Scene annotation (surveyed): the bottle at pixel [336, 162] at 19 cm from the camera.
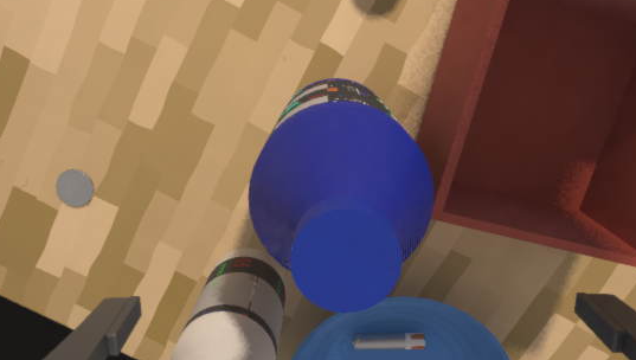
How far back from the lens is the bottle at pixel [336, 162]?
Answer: 19 cm
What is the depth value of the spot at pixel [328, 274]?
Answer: 16.2 cm
